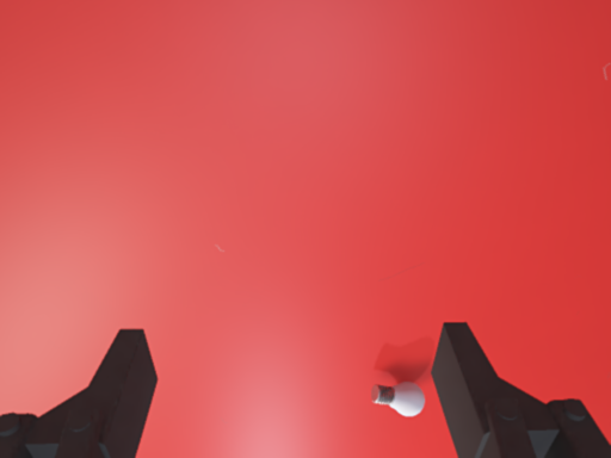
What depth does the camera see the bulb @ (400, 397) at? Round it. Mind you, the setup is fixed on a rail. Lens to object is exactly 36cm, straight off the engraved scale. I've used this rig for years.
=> 36cm, as you mentioned.
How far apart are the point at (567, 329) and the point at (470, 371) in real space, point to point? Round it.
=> Straight line: 27cm.
